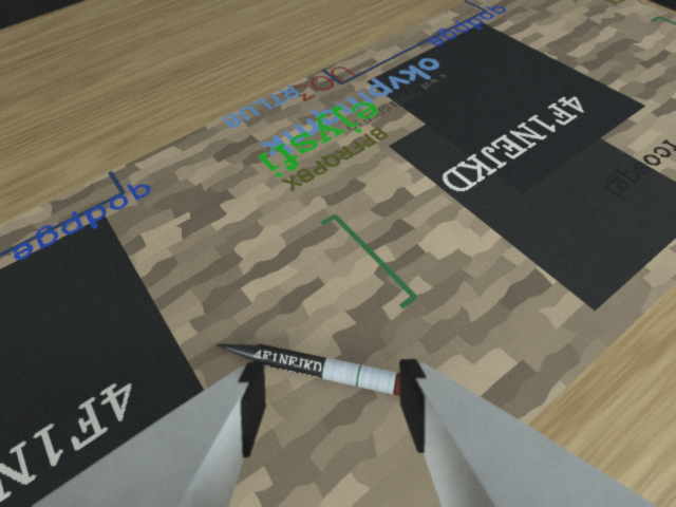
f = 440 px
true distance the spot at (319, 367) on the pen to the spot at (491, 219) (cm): 14.8
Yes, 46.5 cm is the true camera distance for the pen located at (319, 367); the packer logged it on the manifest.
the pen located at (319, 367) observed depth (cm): 46.5
